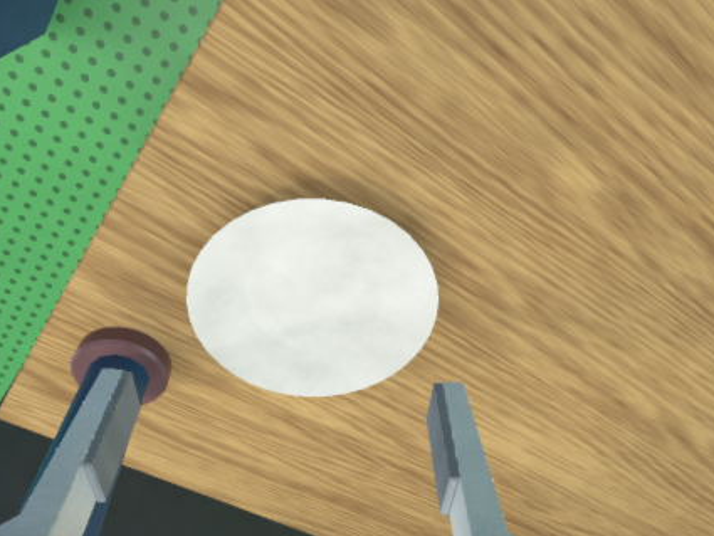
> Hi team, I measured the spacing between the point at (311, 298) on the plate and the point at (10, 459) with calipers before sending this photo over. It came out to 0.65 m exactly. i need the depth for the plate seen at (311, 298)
~0.593 m
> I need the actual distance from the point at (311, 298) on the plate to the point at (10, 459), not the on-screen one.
0.65 m
